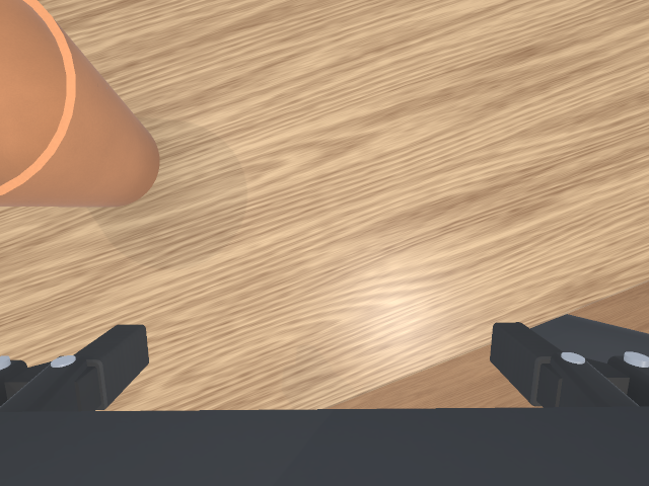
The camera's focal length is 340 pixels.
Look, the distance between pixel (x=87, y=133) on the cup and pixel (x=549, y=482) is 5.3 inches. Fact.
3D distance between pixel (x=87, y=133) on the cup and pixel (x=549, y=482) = 5.3 inches
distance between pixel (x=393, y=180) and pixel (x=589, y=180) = 4.4 inches
